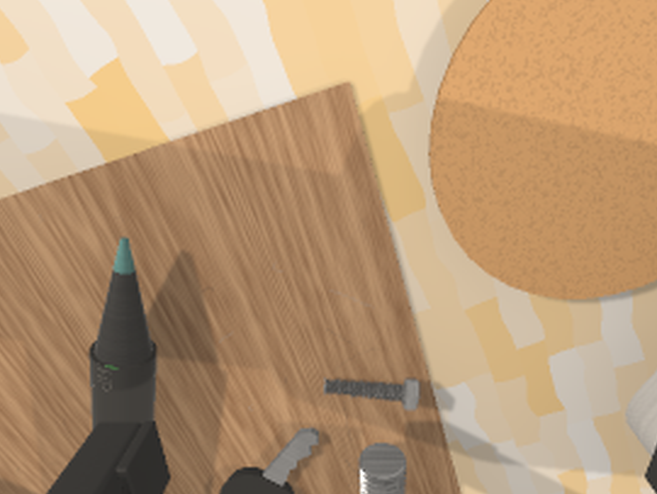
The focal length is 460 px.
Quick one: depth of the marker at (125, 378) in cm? about 13.2 cm
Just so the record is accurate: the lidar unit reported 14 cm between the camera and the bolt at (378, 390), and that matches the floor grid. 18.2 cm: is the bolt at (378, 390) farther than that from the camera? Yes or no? no
